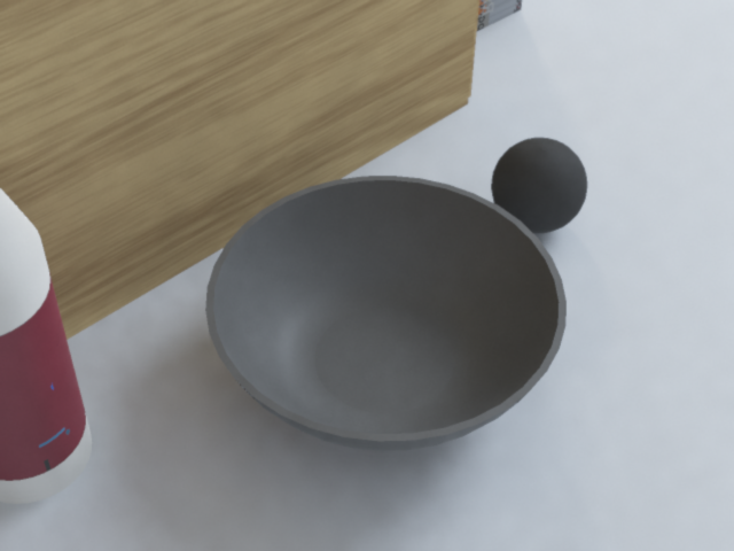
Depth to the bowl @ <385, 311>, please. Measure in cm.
roughly 51.3 cm
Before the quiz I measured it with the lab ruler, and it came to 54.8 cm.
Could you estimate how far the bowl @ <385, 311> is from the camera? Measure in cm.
54.8 cm
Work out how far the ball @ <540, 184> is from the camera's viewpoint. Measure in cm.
roughly 55.7 cm
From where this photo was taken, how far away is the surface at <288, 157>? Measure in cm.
roughly 57.8 cm
